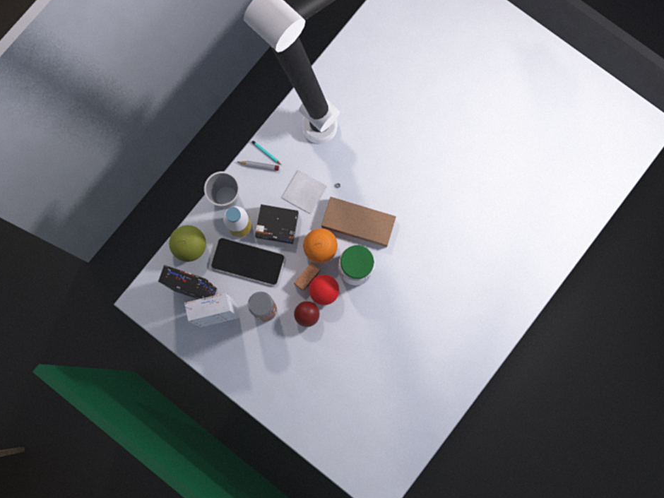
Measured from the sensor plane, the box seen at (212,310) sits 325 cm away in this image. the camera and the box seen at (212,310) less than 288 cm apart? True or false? False.
